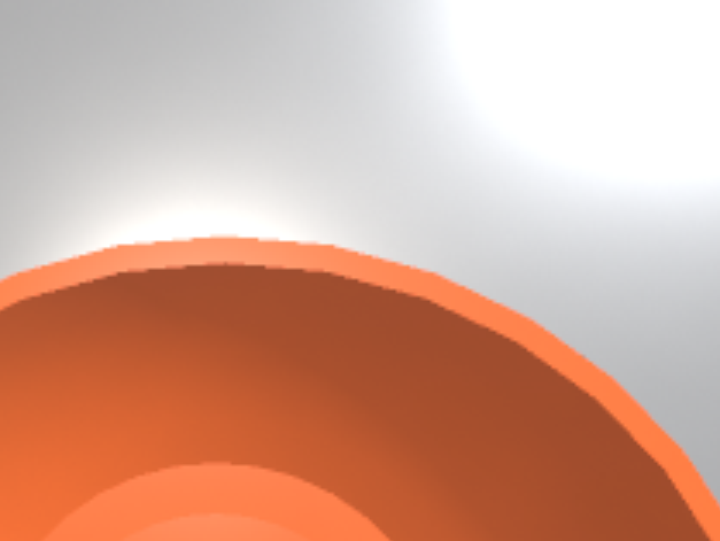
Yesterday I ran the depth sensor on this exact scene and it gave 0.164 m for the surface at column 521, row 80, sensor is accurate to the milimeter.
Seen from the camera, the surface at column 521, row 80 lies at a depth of 0.164 m.
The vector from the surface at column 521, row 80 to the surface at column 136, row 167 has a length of 0.072 m.
